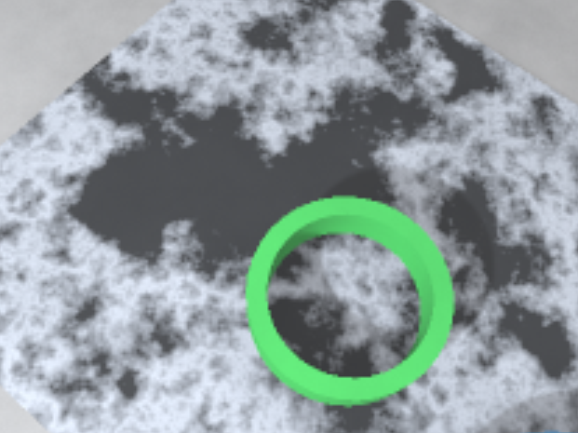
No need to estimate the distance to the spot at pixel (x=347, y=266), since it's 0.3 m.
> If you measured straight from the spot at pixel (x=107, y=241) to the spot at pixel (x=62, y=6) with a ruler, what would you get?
A straight line from the spot at pixel (x=107, y=241) to the spot at pixel (x=62, y=6) would be 0.149 m long.
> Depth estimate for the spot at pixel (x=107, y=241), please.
The range from the camera to the spot at pixel (x=107, y=241) is 0.3 m.
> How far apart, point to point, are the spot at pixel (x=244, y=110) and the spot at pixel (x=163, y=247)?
A straight line from the spot at pixel (x=244, y=110) to the spot at pixel (x=163, y=247) would be 0.088 m long.
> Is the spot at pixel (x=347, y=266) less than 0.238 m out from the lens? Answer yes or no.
no
